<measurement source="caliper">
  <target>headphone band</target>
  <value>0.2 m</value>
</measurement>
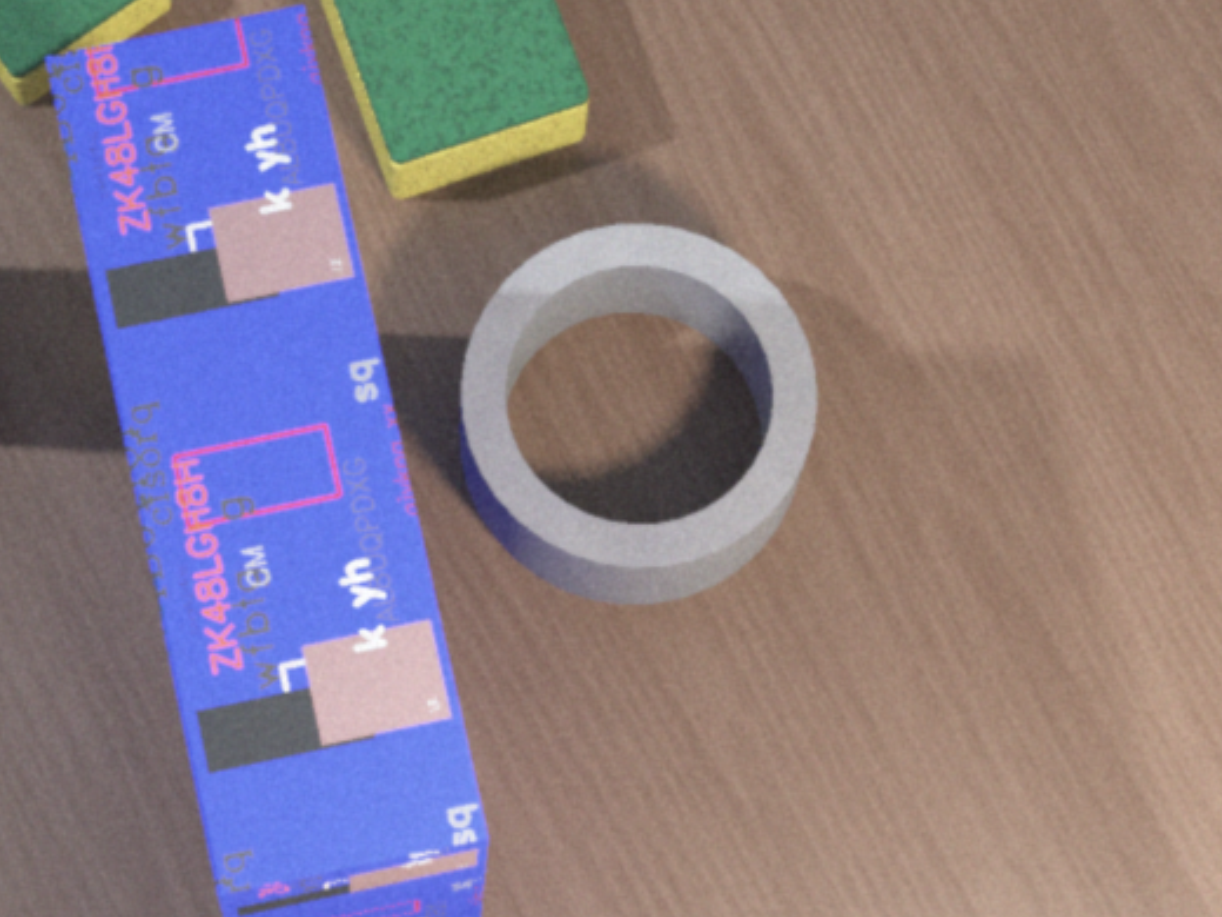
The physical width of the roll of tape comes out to 0.1 m.
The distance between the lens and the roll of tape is 1.3 m.
